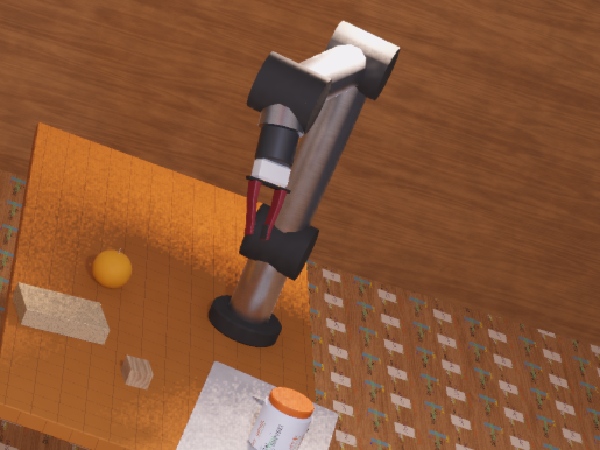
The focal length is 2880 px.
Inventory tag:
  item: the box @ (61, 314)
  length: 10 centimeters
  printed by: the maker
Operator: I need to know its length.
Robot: 10 centimeters.
